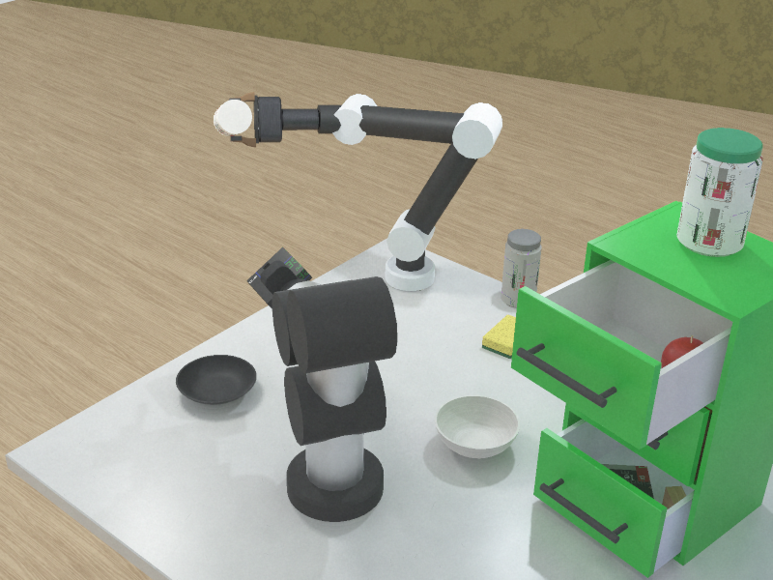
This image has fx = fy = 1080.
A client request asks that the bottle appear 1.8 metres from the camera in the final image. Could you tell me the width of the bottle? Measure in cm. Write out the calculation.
Depth ≈ 190.0 cm
Endpoints: (216, 126), (249, 109)
Apparent size = √((249 - 216)² + (126 - 109)²) = 37 px
Real size = depth × apparent size / focal length = 190.0 × 37 / 1080 = 6.5 cm
